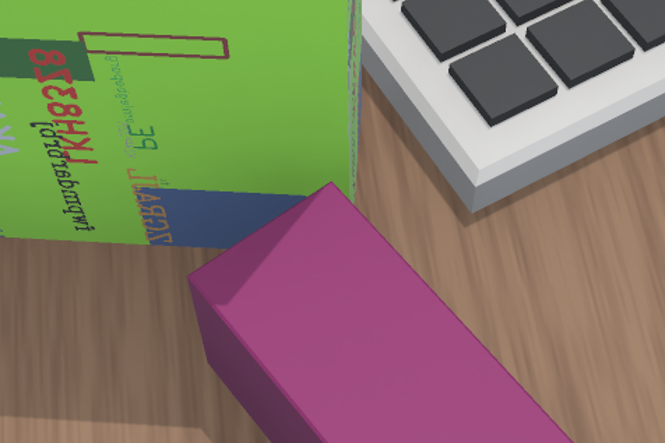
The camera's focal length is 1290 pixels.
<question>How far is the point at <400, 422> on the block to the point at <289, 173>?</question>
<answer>about 5.5 cm</answer>
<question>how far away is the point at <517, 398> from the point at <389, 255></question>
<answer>about 3.3 cm</answer>
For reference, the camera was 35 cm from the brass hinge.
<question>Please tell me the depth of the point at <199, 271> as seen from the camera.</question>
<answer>about 21.9 cm</answer>
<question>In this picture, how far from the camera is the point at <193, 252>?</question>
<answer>about 26.3 cm</answer>
